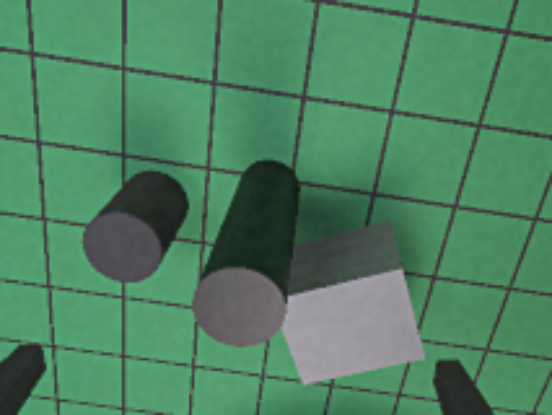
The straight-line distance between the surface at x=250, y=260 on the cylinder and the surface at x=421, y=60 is 9.1 cm.
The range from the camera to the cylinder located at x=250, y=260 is 12.5 cm.
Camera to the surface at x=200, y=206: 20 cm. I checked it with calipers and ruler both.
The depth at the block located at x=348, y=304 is 17 cm.
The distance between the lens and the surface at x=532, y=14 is 16.7 cm.
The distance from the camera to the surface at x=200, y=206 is 20 cm.
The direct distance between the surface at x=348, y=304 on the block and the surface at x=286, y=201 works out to 3.8 cm.
